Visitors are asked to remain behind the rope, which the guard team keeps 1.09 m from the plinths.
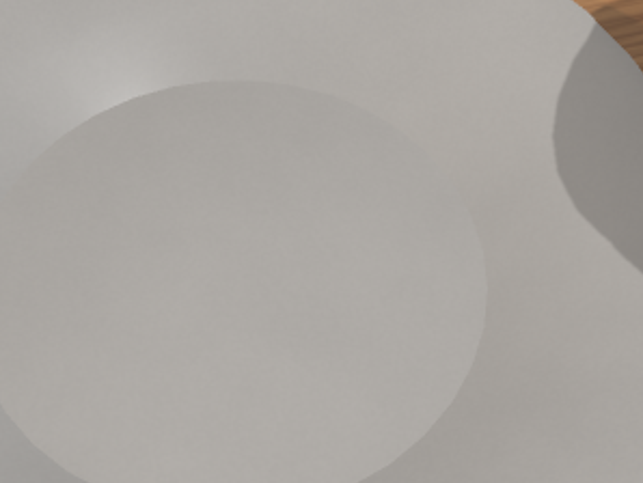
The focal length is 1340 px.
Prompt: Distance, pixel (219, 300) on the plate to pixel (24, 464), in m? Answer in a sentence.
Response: It's about 0.04 m.

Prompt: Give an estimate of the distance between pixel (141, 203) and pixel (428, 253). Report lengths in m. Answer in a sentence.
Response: It comes to 0.048 m.

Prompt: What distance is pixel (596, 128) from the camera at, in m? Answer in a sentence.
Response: I'd say 0.219 m.

